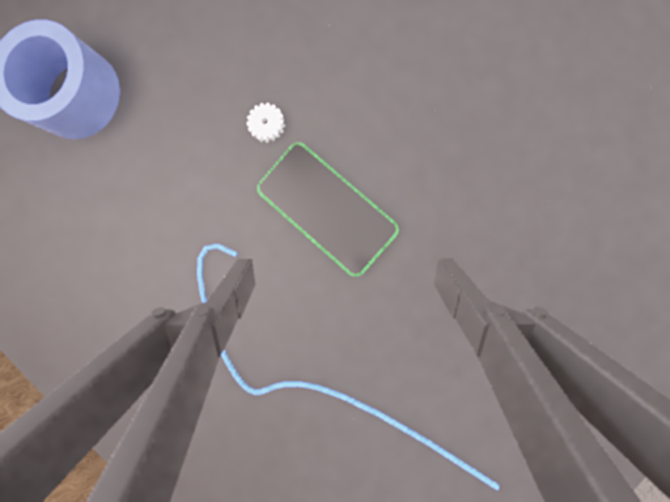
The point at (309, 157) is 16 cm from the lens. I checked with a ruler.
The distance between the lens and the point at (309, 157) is 16 cm.
